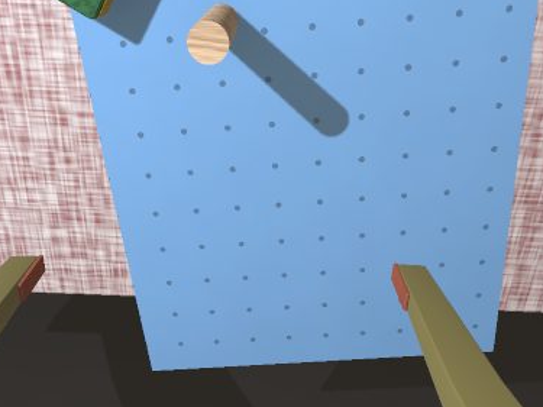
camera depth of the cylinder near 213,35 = 24.3 cm
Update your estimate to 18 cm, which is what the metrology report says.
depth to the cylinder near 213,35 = 18 cm
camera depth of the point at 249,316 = 29.7 cm
